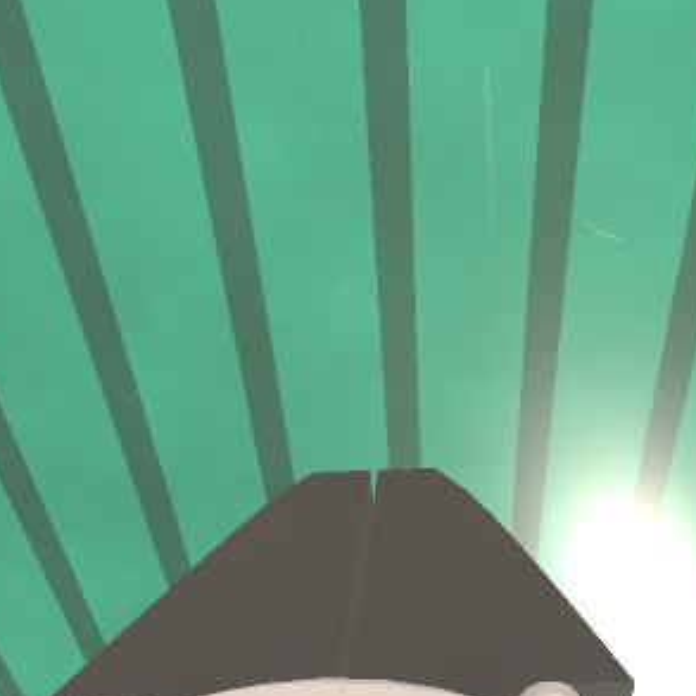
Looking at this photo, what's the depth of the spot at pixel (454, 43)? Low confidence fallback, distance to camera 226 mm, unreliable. Roughly 186 mm.
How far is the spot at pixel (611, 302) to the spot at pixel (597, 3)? Roughly 75 mm.
